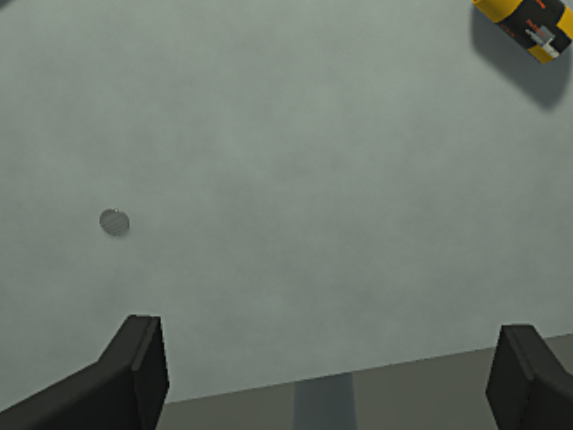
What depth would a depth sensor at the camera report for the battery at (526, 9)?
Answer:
The z-distance from the camera to the battery at (526, 9) is 14 inches.
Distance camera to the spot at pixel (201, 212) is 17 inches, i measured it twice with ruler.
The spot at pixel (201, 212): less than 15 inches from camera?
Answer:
no
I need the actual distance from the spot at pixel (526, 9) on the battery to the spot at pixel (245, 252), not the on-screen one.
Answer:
The segment joining the spot at pixel (526, 9) on the battery and the spot at pixel (245, 252) has a length of 10 inches.
